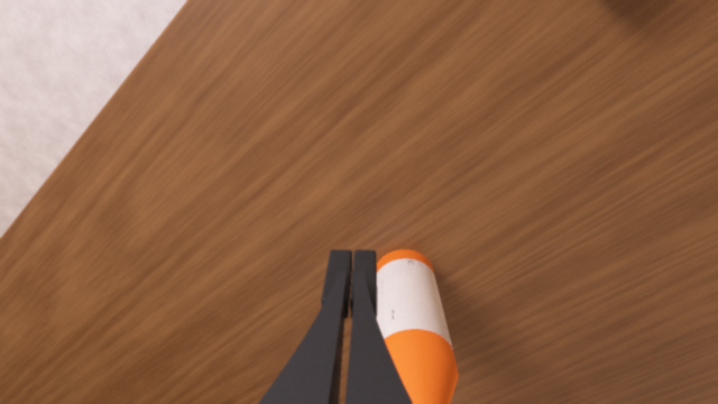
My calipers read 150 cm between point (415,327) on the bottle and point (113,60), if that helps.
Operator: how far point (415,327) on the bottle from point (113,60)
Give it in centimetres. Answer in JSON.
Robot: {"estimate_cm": 150}
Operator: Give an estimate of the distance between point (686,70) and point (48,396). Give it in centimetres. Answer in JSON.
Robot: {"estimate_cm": 86.3}
